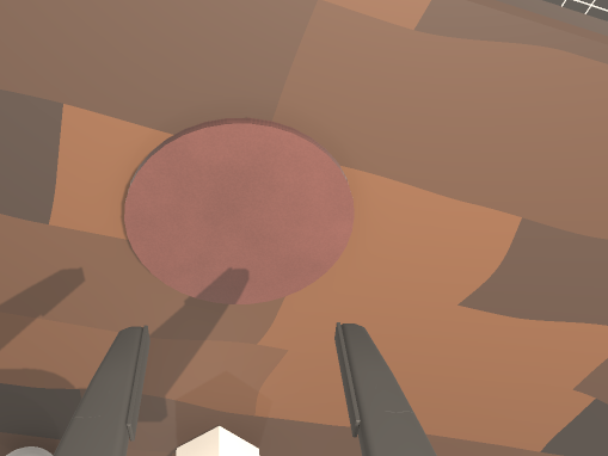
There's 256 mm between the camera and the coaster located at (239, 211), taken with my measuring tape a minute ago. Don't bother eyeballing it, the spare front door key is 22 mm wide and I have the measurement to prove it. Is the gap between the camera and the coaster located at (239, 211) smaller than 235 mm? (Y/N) N
